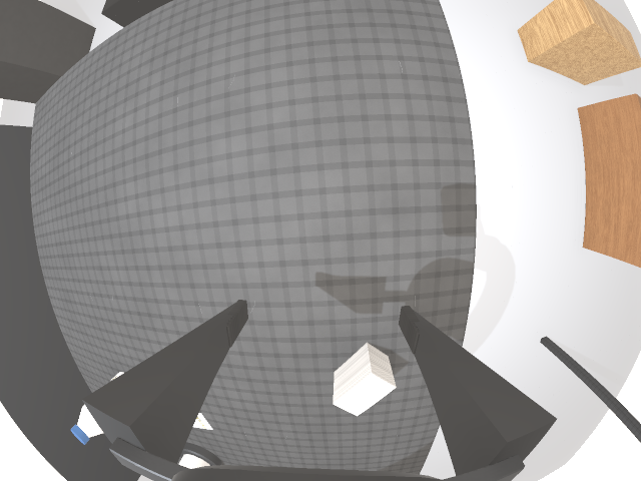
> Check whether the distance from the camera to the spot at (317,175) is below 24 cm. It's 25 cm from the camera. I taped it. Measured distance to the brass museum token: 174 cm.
no
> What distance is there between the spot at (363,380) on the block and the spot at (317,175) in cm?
22 cm
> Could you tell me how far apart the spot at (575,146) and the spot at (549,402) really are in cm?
245 cm
